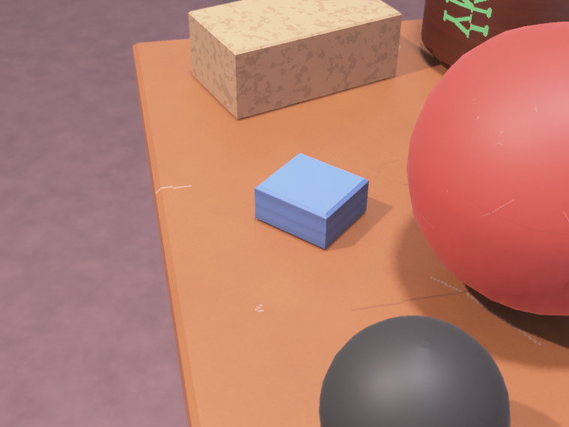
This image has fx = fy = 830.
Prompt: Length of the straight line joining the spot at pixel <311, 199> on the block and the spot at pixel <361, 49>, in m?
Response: 0.095 m

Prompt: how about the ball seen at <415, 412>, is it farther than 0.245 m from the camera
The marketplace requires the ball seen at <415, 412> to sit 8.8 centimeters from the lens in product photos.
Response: no

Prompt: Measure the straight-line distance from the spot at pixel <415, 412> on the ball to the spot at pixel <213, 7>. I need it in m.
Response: 0.207 m

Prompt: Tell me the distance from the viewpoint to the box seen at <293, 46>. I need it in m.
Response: 0.3 m

